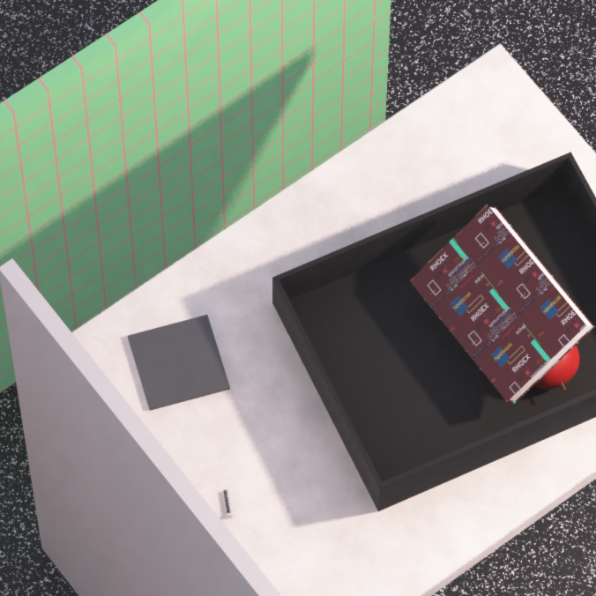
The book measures 14 cm across.
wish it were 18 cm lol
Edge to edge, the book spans 14 cm.
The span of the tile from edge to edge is 10 cm.
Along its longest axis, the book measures 20 cm.
